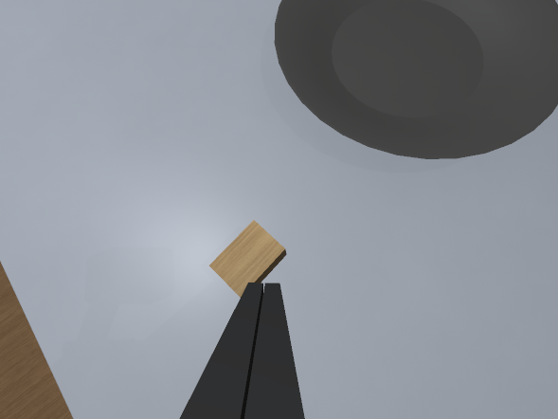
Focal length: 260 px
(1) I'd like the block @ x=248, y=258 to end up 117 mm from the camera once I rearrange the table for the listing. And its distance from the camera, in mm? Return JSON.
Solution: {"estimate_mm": 139}
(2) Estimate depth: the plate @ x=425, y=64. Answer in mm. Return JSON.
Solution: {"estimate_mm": 194}
